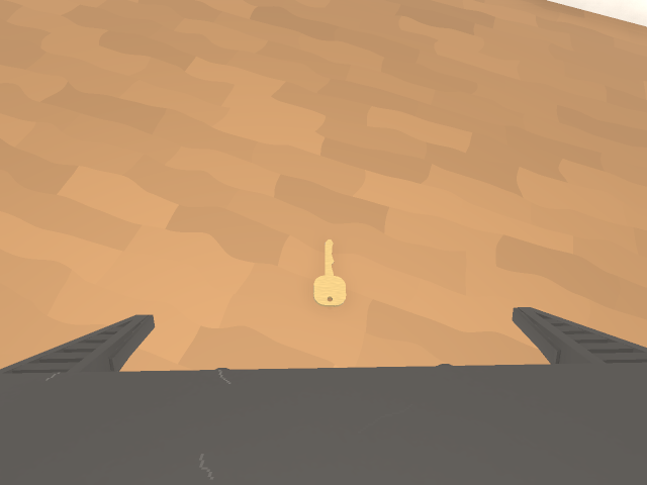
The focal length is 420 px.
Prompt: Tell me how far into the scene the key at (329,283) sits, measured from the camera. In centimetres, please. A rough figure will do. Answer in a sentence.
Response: Relative to the camera, the key at (329,283) sits at a depth of 32cm.

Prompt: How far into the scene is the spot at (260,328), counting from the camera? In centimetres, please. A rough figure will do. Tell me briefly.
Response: The spot at (260,328) is at a depth of 30cm.

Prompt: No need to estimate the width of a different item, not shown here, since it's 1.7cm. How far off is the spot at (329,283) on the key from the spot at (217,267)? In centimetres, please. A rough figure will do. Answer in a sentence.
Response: A straight line from the spot at (329,283) on the key to the spot at (217,267) would be 9cm long.

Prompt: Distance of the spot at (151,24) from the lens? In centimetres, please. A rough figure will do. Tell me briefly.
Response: The depth of the spot at (151,24) is 46cm.

